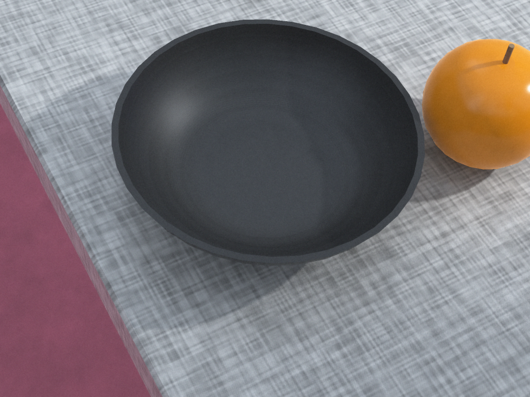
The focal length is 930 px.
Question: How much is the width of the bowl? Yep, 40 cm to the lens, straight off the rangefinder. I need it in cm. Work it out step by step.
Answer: Distance ≈ 40.0 cm, as given
Edge pixels: (115, 107), (419, 177)
Apparent size = √((419 - 115)² + (177 - 107)²) = 312 px
Actual size = distance · apparent size / focal length = 40.0 · 312 / 930 = 13.4 cm
